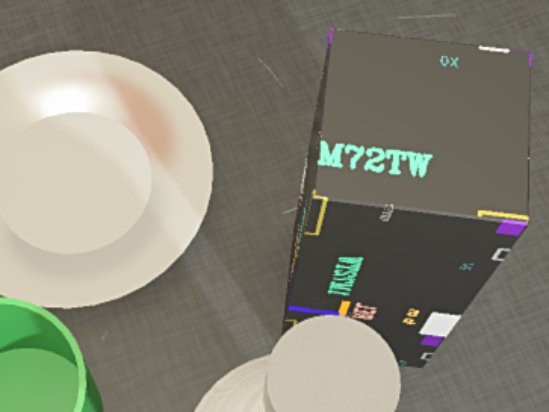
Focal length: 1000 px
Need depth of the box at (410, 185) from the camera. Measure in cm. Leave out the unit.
36
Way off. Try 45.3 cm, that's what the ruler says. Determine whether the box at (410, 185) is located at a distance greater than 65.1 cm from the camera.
nope
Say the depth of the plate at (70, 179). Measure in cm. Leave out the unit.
71.3
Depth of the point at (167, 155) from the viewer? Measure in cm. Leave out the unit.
71.8
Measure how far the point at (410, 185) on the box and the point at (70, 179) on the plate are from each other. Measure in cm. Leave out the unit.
33.3
